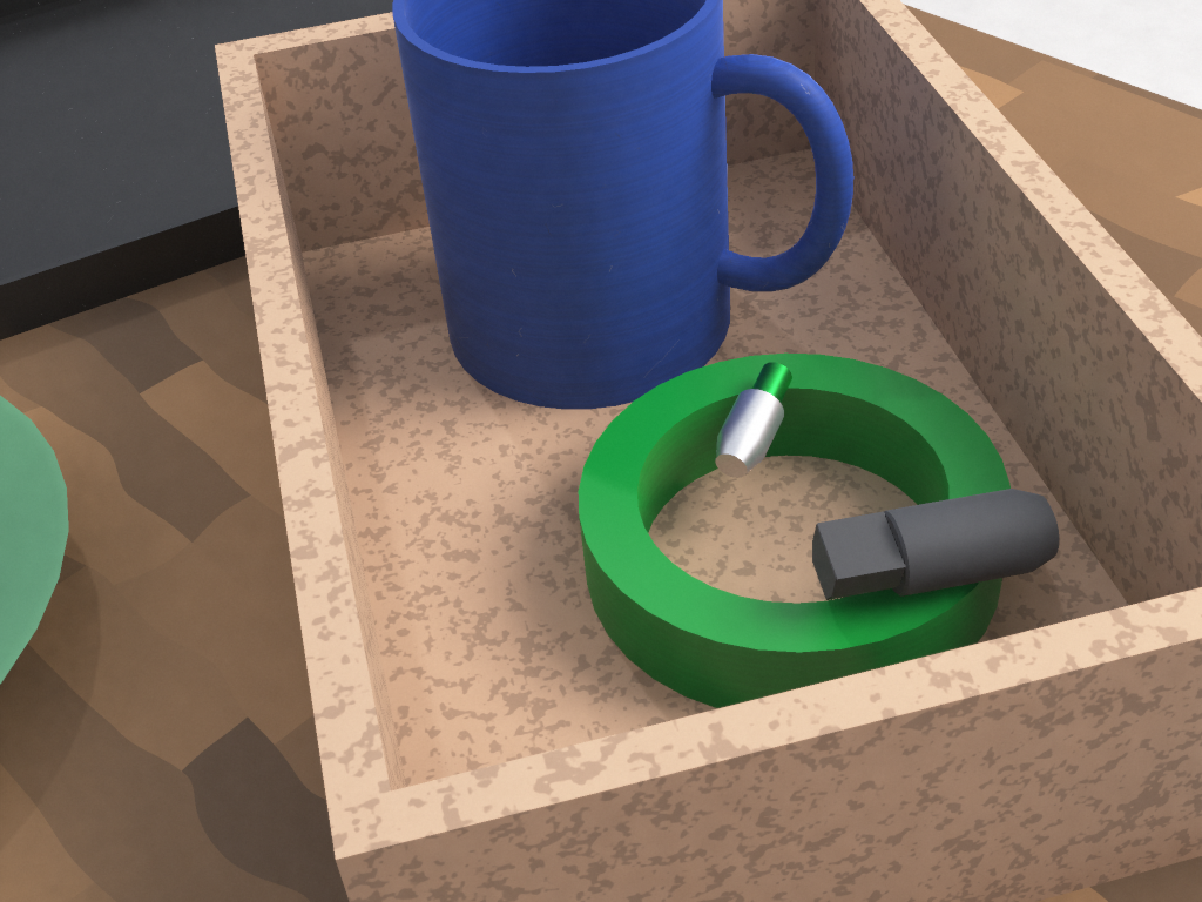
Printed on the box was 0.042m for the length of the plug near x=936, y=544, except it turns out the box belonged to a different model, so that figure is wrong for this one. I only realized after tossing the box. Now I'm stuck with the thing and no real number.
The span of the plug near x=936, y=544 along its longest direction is 0.055m.
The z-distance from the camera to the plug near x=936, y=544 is 0.347m.
